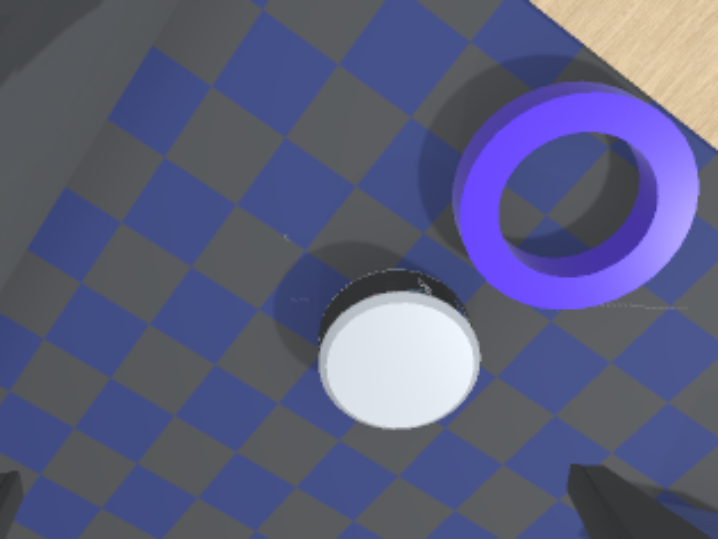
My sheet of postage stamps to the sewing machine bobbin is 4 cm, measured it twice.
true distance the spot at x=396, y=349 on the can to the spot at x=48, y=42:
29 cm
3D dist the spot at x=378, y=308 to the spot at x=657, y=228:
14 cm
